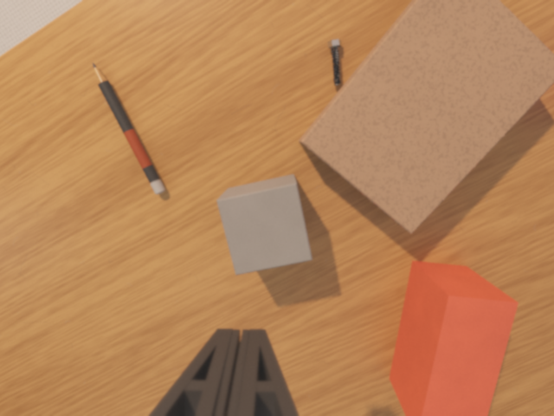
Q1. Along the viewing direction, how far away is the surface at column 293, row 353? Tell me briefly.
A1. Estimated at 27.7 centimetres.

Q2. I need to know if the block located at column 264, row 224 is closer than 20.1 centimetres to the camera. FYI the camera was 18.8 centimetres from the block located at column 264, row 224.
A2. yes

